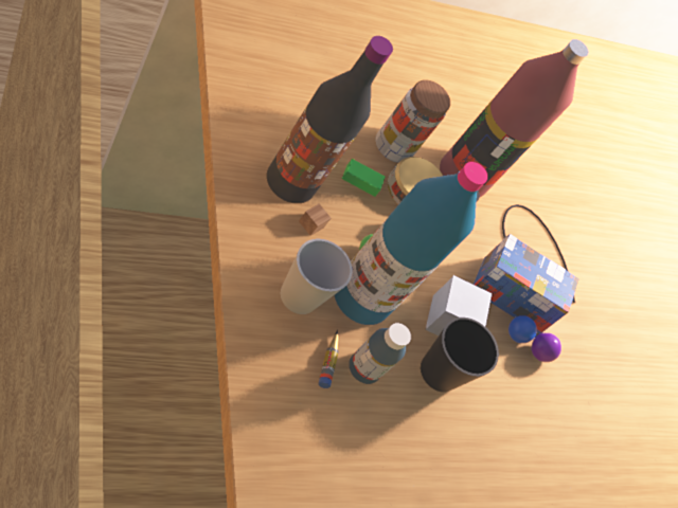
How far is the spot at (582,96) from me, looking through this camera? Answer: 1823 millimetres
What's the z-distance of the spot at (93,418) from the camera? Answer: 893 millimetres
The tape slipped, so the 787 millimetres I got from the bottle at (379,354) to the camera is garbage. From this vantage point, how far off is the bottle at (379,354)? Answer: 1283 millimetres
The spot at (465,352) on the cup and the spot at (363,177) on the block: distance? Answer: 298 millimetres
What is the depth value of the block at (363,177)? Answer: 1492 millimetres
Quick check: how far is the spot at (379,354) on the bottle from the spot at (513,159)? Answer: 401 millimetres
